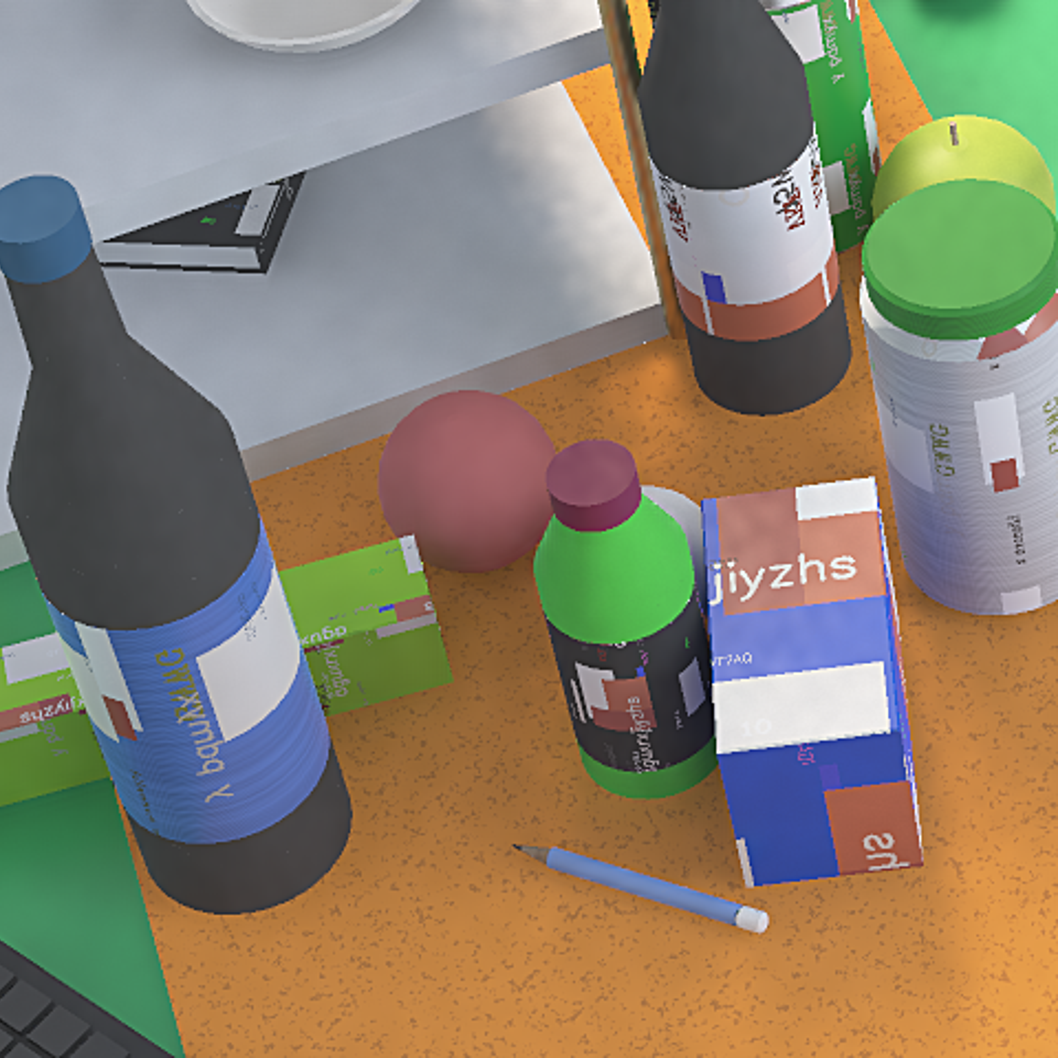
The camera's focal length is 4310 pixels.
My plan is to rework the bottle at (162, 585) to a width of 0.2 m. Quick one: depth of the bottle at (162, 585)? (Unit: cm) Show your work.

True span ≈ 7.4 cm
Edge pixels: (39, 579), (256, 506)
Apparent span = √((256 − 39)² + (579 − 506)²) = 229 px
Depth = focal length × true span ÷ apparent span = 4310 × 7.4 ÷ 229 = 139.3 cm
